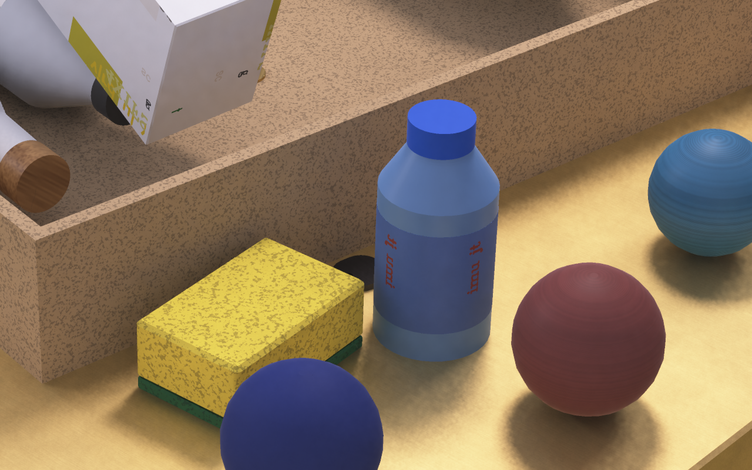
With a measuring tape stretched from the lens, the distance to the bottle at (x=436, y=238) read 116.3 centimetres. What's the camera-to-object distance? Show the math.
Depth ≈ 116.3 cm (given)
Answer: 116.3 cm
